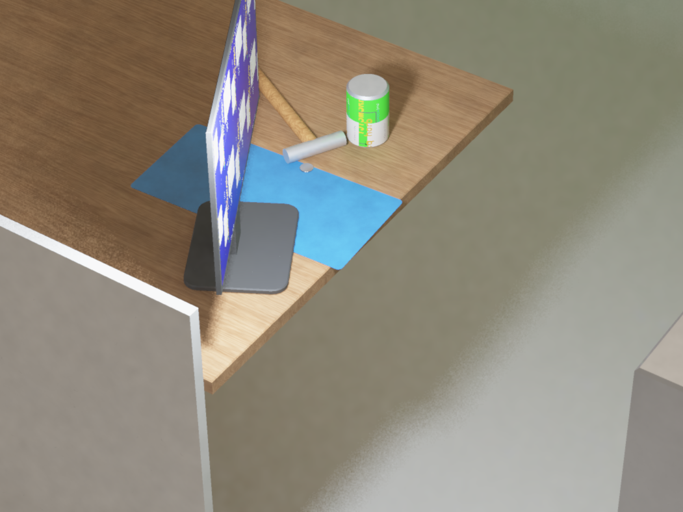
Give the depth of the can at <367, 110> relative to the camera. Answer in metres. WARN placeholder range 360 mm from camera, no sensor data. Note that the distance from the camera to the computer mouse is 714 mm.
About 3.5 m
